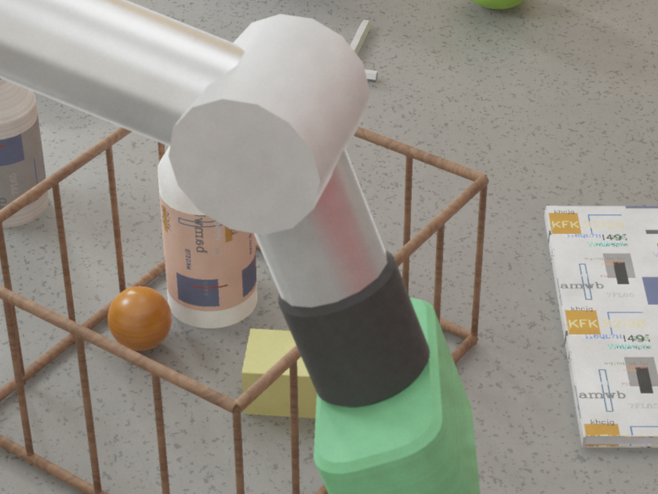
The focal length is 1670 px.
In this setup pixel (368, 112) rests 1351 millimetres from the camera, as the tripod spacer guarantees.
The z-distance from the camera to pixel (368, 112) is 1351 millimetres.
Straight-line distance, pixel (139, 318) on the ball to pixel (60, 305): 92 millimetres.
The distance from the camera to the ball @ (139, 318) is 1090 millimetres.
